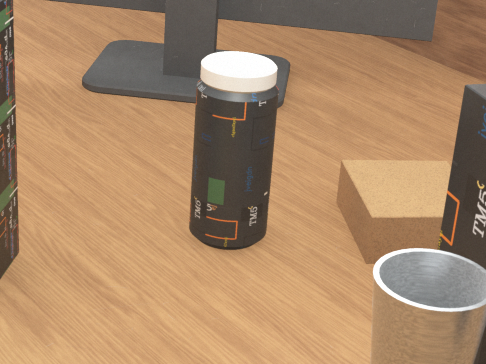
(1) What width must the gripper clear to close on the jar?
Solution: 6 centimeters.
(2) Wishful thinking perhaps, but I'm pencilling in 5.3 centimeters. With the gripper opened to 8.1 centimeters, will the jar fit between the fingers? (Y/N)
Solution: Y.
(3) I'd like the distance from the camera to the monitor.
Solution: 112.7 centimeters.
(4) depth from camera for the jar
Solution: 77.2 centimeters.
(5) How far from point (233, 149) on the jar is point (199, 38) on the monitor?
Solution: 38.5 centimeters.
